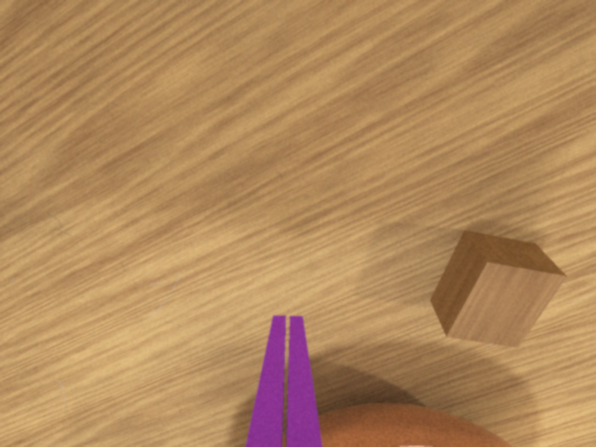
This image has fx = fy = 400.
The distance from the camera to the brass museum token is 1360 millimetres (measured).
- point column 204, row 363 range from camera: 187 millimetres
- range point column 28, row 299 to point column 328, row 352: 130 millimetres
